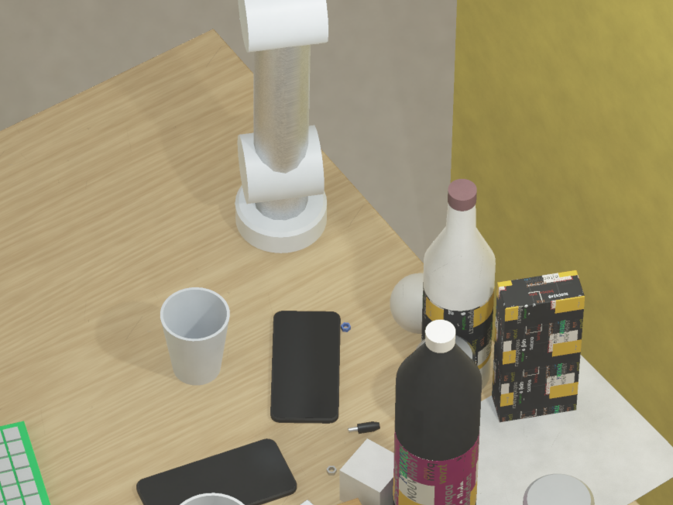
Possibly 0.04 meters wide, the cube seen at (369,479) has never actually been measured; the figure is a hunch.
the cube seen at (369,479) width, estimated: 0.06 meters
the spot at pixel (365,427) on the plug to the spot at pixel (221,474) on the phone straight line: 0.17 meters
